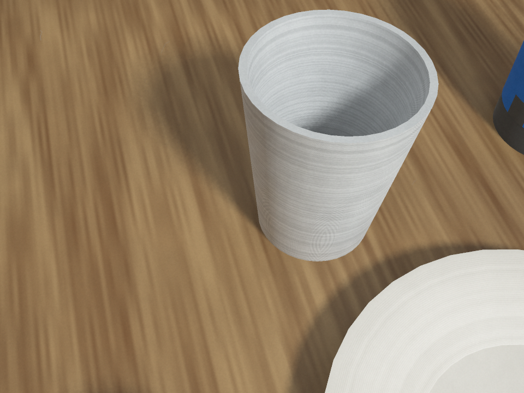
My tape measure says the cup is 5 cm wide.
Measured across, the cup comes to 5 cm.
